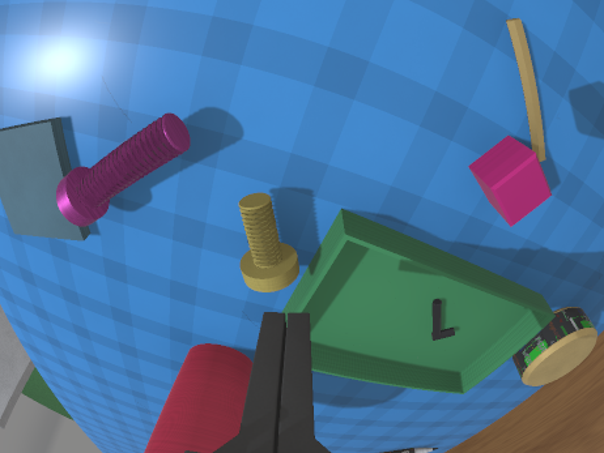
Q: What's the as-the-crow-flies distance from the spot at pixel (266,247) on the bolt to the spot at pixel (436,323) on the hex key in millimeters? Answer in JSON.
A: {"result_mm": 132}
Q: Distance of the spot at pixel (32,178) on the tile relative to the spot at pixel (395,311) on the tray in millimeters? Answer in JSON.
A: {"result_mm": 252}
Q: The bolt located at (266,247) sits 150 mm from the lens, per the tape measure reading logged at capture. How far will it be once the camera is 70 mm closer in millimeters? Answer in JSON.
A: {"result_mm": 80}
